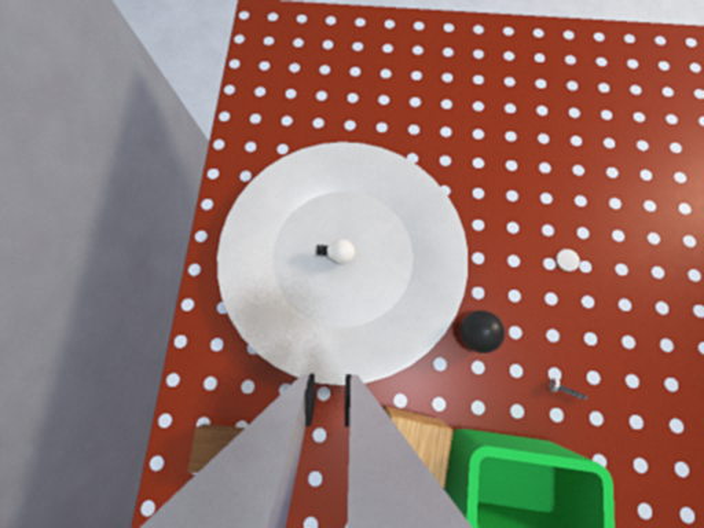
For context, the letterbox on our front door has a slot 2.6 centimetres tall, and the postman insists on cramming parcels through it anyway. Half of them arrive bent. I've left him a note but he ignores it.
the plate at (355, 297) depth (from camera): 36 centimetres
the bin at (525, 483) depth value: 32 centimetres
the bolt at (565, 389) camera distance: 34 centimetres
